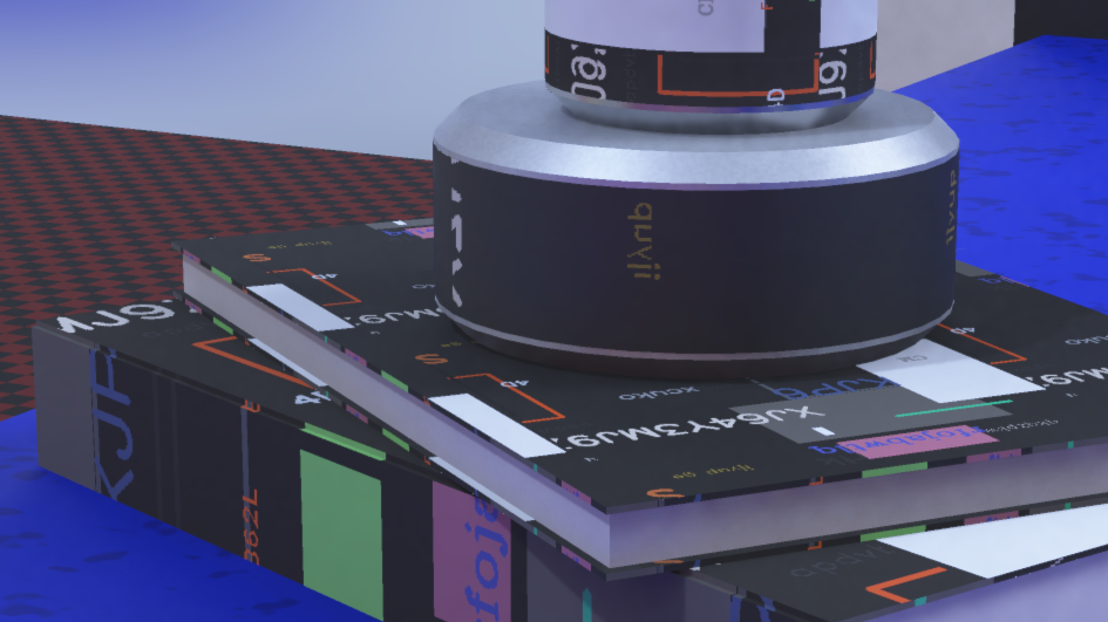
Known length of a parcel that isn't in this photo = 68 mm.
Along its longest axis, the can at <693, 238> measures 83 mm.
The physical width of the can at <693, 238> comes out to 37 mm.
